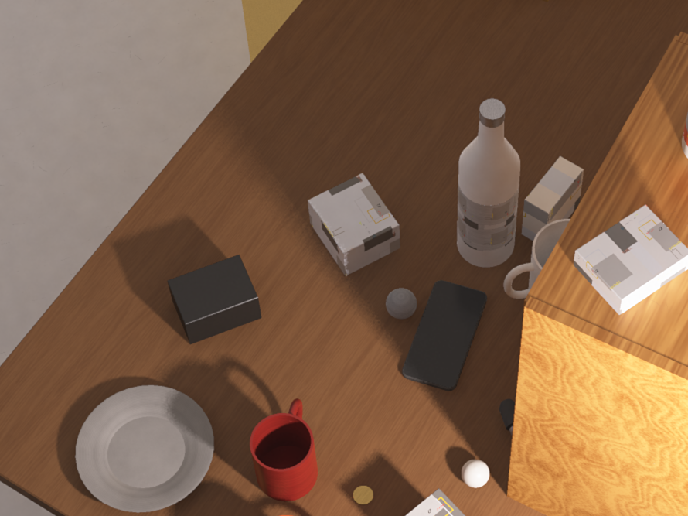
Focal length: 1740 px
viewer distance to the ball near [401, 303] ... 7.3 ft.
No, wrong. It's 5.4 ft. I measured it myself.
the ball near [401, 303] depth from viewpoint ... 5.4 ft.
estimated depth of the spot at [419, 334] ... 5.4 ft.
